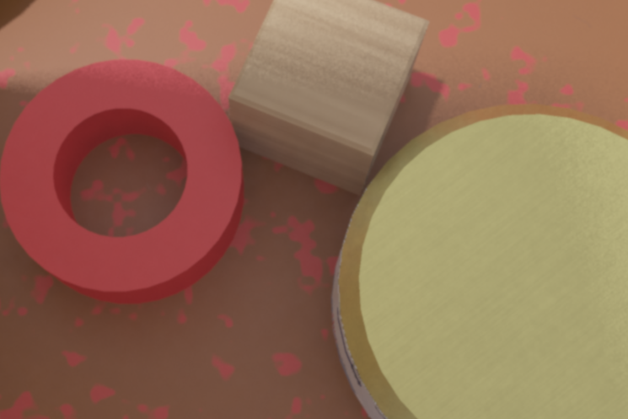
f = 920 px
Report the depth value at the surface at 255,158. 24 cm.
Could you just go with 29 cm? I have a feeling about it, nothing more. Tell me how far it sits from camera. 24 cm.
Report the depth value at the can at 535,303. 19 cm.
